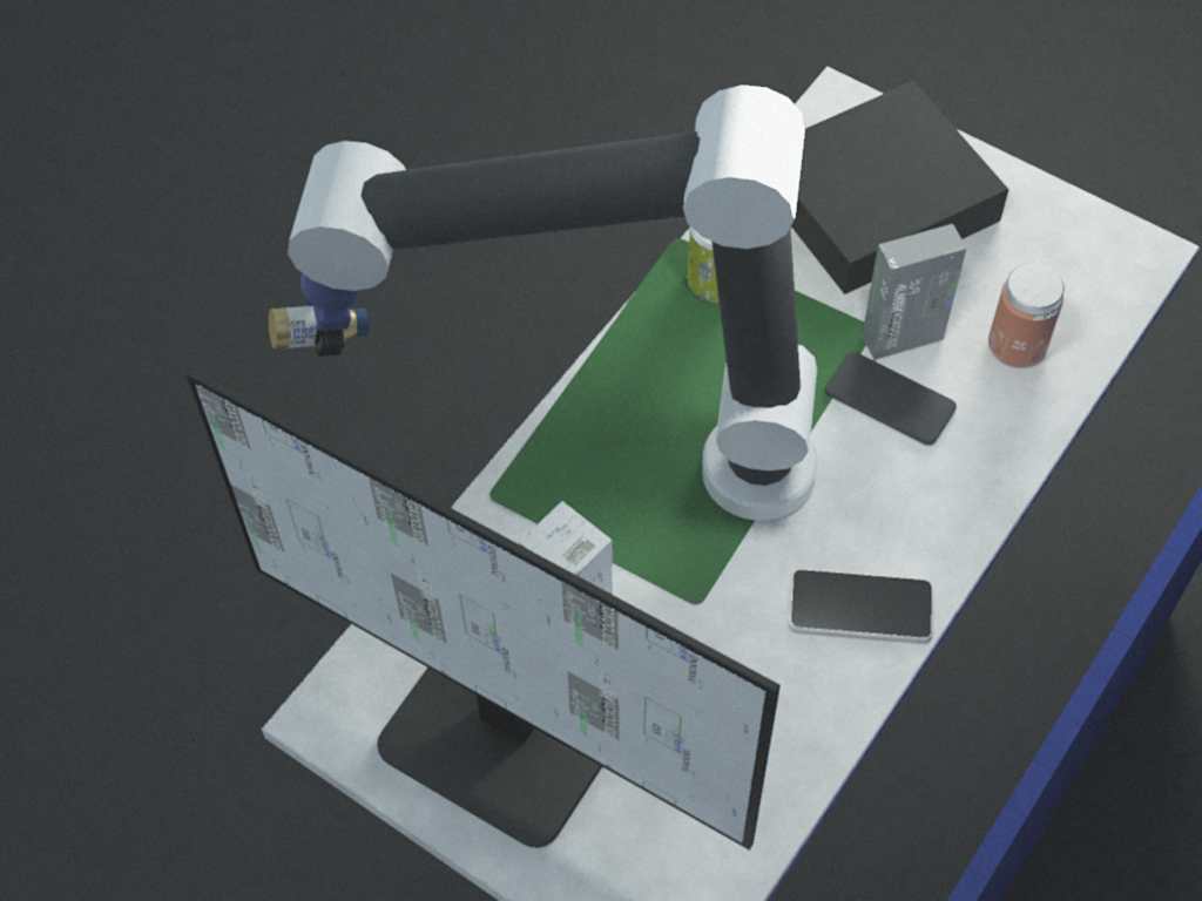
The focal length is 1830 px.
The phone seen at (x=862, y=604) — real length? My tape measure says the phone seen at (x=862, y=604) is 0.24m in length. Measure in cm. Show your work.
Physical size ≈ 24.0 cm (from the question)
No estimate is needed, so the answer is 24.0 cm.
